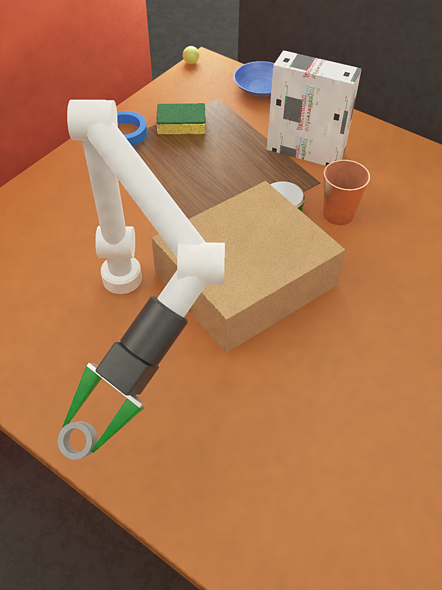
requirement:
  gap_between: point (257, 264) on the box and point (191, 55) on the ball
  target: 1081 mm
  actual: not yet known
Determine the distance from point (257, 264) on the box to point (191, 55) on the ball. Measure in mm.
772
